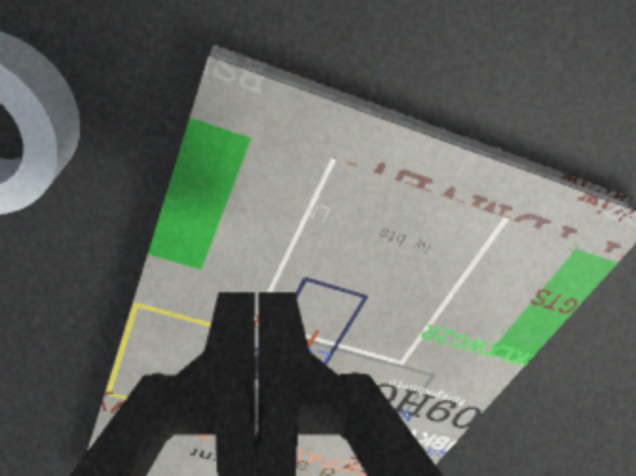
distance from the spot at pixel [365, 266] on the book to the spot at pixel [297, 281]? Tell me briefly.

Approximately 2.3cm.

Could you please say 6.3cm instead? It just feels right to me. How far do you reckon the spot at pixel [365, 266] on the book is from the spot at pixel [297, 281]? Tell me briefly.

The distance is about 2.3cm.

